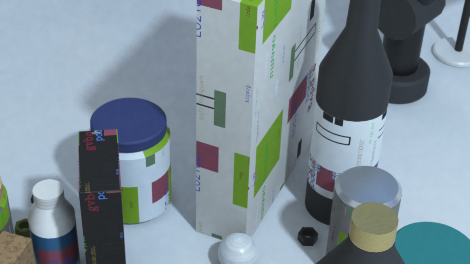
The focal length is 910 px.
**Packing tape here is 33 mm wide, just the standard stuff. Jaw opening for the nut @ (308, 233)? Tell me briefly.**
Around 22 mm, I'd say.

